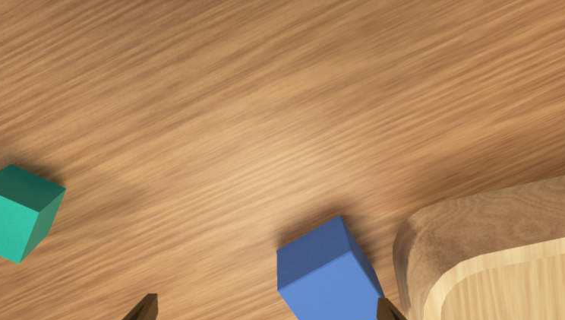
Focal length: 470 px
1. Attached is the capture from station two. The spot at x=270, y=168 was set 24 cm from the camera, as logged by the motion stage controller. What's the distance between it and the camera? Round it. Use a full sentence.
The spot at x=270, y=168 sits 24 cm from the camera.
